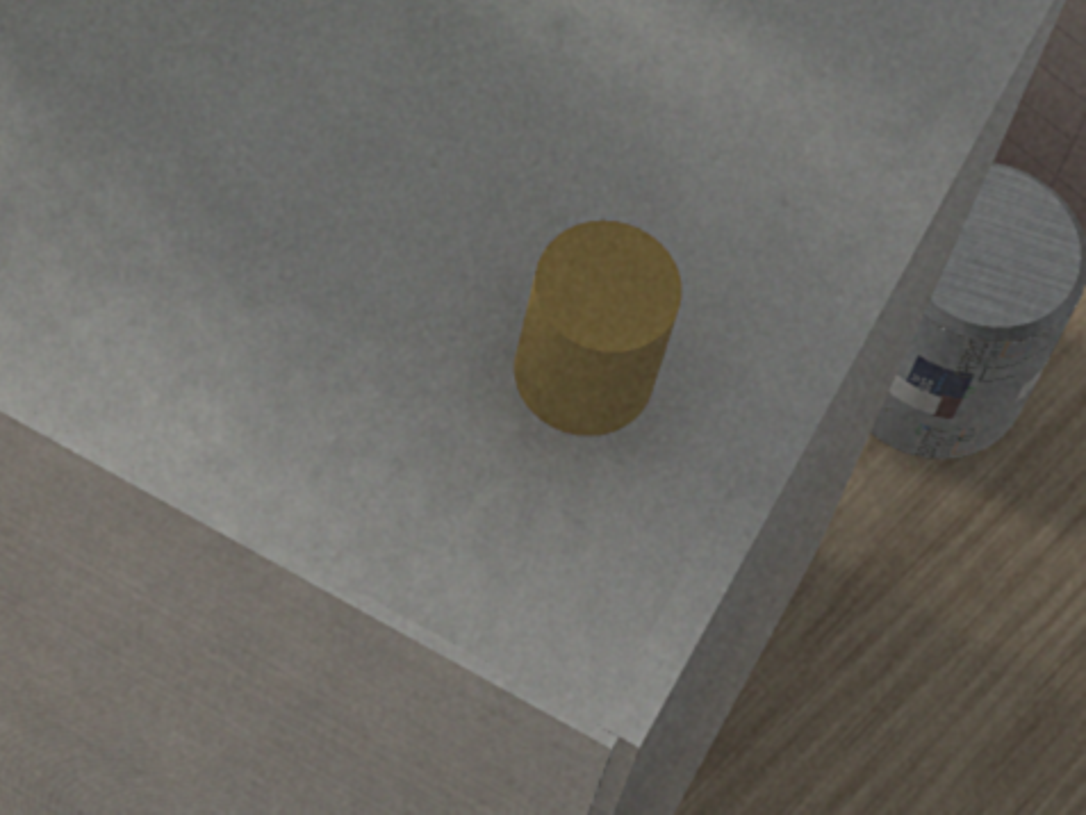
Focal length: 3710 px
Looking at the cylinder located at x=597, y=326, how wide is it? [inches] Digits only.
1.3
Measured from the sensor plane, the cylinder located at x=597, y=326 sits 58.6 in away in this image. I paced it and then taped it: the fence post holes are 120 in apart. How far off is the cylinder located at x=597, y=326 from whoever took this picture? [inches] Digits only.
58.6
